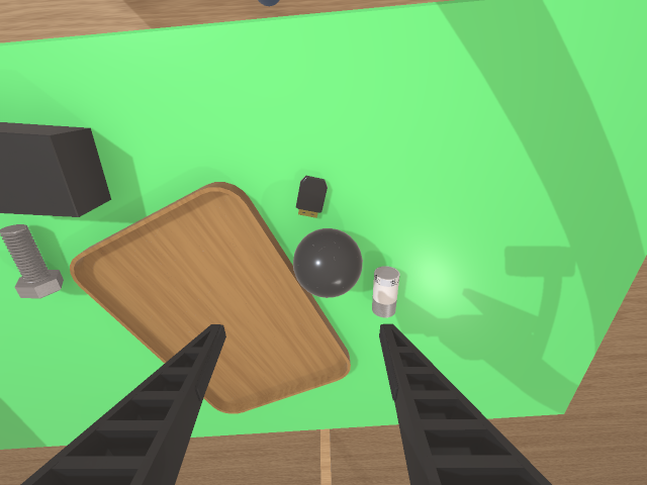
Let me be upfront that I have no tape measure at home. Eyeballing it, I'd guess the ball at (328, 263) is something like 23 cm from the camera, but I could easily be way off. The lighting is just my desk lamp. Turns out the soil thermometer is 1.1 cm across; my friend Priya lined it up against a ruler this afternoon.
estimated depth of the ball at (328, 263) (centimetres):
23.9
